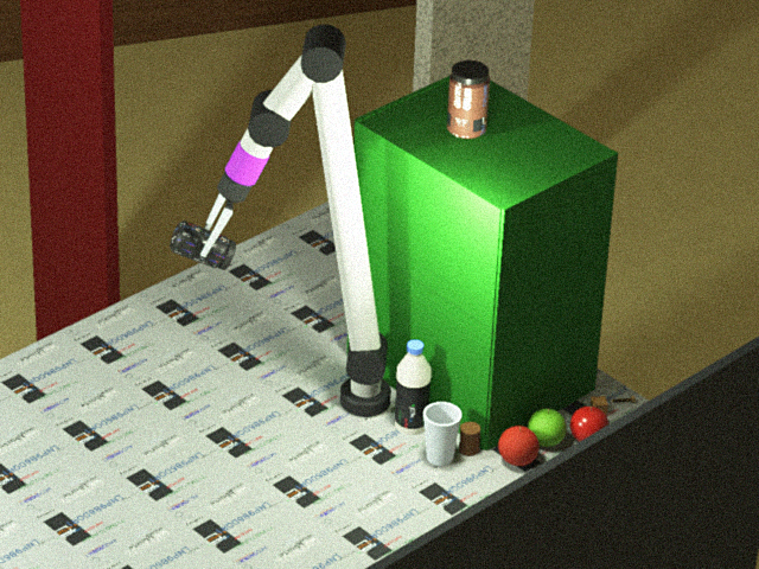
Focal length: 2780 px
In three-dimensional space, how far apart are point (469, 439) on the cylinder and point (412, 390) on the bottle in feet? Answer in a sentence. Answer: Going straight from point (469, 439) on the cylinder to point (412, 390) on the bottle covers 0.5 feet.
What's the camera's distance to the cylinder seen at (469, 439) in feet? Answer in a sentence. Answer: The distance from the camera to the cylinder seen at (469, 439) is 17.5 feet.
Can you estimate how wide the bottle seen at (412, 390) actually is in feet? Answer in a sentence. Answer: The width across the bottle seen at (412, 390) works out to 0.2 feet.
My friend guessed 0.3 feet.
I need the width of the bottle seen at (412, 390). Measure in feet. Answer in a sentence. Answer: For the bottle seen at (412, 390), the width is 0.2 feet.
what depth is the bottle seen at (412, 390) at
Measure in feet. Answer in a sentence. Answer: The bottle seen at (412, 390) has a depth from the camera of 17.5 feet.
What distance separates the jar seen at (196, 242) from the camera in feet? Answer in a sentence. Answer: The jar seen at (196, 242) has a depth from the camera of 17.2 feet.
